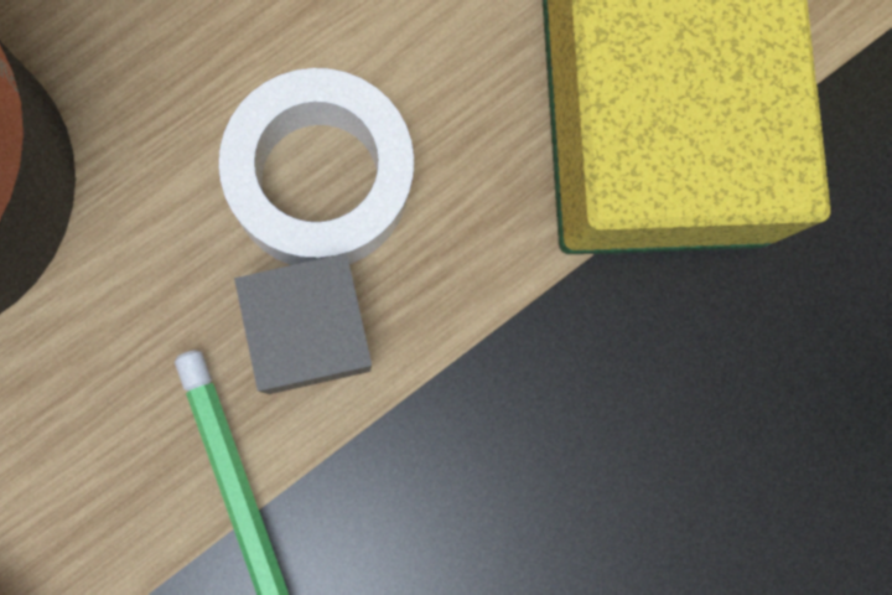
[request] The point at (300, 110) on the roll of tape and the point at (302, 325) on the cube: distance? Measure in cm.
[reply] About 6 cm.
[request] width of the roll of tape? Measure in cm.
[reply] About 4.9 cm.
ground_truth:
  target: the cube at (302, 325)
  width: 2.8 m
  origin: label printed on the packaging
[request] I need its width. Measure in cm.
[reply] 2.8 m can't be right. It looks like about 2.8 cm.
